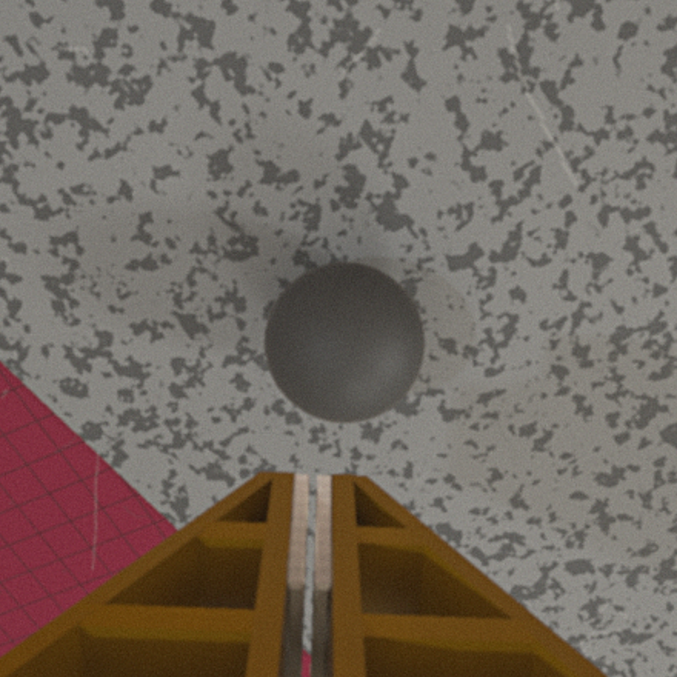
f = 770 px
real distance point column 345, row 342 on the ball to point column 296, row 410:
4.8 cm
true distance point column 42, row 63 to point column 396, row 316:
8.5 cm
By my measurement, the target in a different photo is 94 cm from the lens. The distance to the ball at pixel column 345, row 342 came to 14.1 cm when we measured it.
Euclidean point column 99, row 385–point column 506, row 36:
11.7 cm
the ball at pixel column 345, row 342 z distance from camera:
14.1 cm
